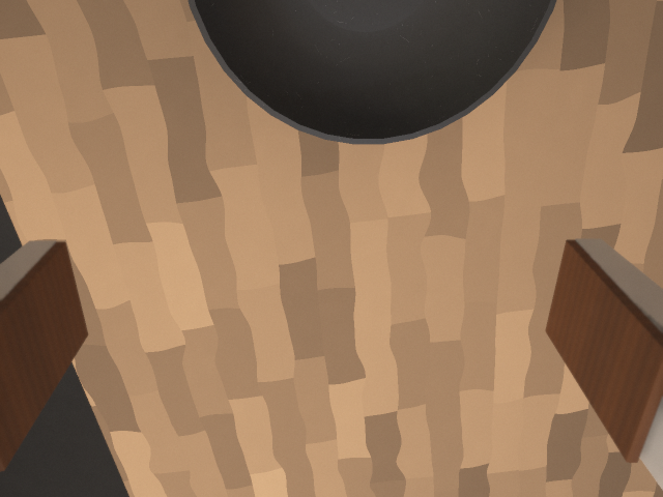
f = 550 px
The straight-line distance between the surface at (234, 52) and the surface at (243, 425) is 0.29 meters.
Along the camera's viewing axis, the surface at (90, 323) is 0.38 meters out.
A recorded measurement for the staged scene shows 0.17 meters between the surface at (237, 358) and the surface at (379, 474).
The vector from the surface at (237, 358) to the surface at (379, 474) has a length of 0.17 meters.
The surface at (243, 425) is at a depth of 0.43 meters.
